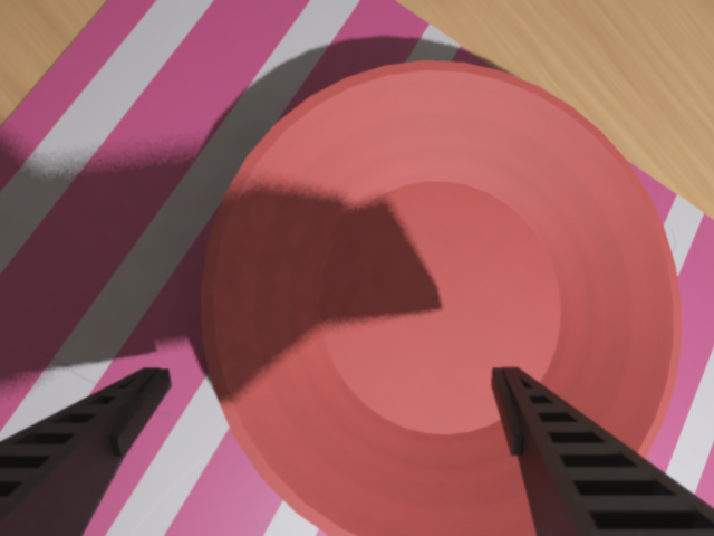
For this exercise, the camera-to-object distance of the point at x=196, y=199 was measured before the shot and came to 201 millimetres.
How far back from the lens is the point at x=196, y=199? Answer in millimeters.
The camera is 201 millimetres from the point at x=196, y=199.
